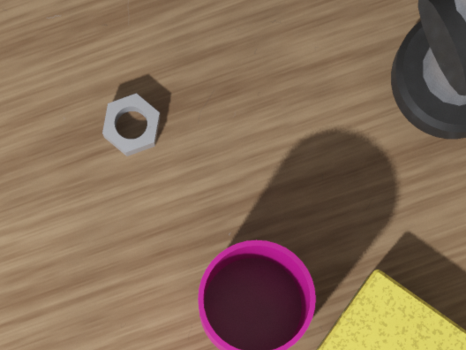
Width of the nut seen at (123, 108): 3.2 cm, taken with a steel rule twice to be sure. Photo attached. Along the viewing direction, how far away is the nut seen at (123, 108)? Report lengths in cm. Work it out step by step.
Physical span = 3.2 cm, as given
Edge pixels: (105, 120), (157, 129)
Span in the image = √((157 − 105)² + (129 − 120)²) = 53 px
Focal length ≈ 1660 px
Distance = focal length × physical span / span in the image = 1660 × 3.2 / 53 = 100.2 cm
